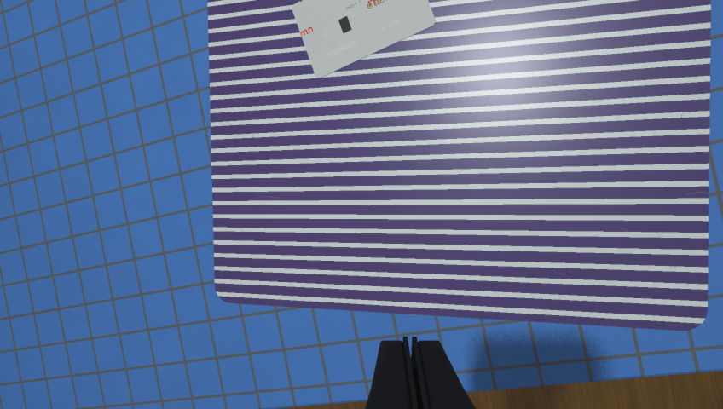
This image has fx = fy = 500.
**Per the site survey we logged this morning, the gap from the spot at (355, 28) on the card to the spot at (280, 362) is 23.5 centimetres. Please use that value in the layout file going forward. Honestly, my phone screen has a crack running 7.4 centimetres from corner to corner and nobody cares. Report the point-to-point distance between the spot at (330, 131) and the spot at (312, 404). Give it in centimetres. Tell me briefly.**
18.9 centimetres

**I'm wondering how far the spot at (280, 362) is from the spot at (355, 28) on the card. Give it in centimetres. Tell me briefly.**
I get 23.5 centimetres.

